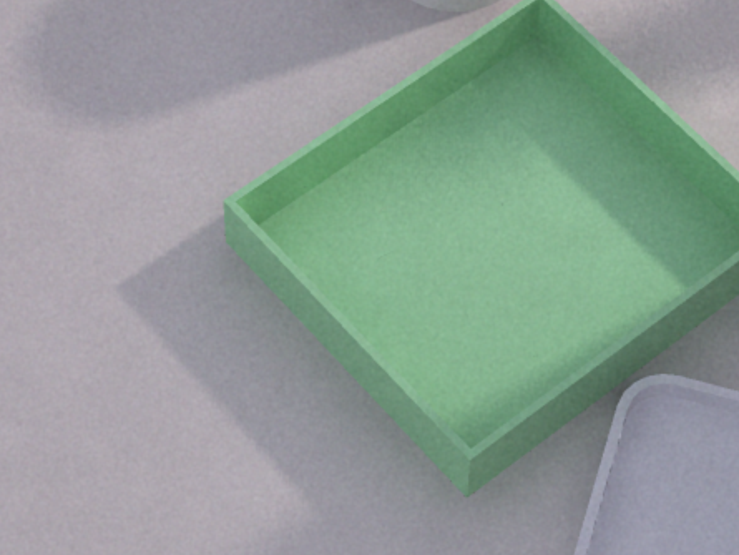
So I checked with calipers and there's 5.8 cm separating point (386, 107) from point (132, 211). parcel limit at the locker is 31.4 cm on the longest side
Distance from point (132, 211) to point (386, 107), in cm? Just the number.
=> 5.8
